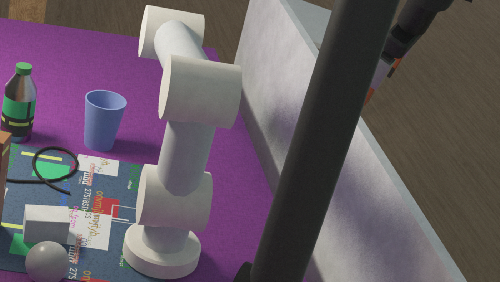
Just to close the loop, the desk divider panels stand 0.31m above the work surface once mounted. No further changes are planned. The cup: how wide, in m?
0.07m.

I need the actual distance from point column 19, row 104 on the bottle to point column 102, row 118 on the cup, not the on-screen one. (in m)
0.16m.

